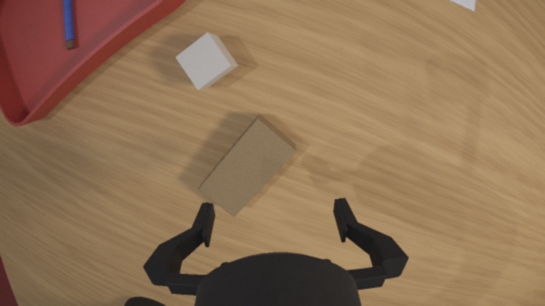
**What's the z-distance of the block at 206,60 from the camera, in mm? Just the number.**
184

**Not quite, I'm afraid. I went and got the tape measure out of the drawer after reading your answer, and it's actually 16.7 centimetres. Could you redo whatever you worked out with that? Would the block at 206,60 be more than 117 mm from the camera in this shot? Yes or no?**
Yes

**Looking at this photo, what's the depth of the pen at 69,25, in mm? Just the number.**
175

